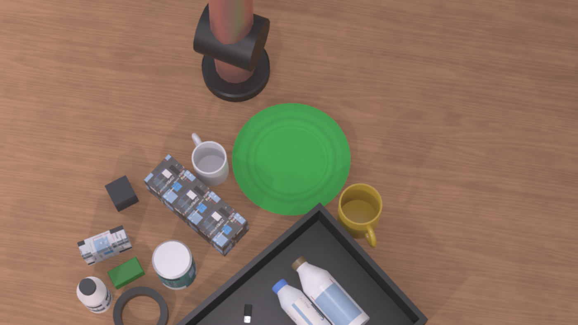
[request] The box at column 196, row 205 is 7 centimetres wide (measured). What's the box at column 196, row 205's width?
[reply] 7 centimetres
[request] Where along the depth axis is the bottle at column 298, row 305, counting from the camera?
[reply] 181 centimetres
